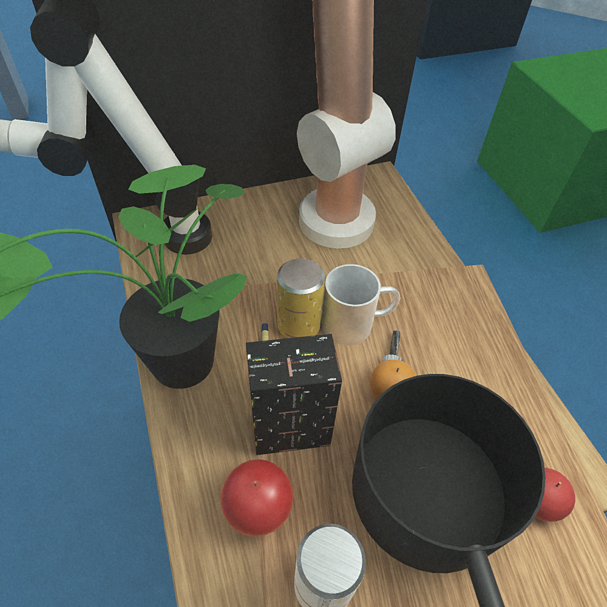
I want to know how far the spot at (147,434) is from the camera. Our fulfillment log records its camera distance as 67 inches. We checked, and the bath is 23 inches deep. 67 inches.
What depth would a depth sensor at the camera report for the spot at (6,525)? 59.6 inches.
